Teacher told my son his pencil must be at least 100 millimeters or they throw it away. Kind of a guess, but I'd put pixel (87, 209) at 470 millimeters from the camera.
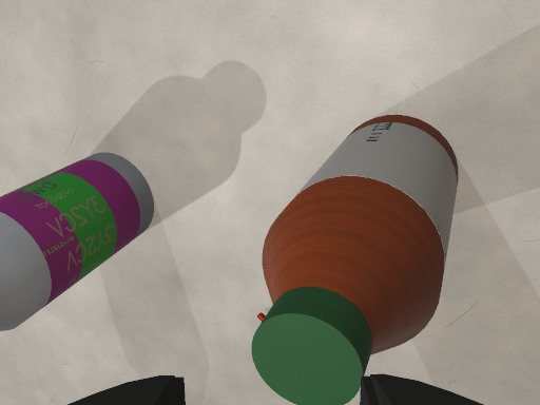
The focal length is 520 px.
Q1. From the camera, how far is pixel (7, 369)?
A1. 454 millimeters

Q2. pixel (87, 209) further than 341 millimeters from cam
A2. no

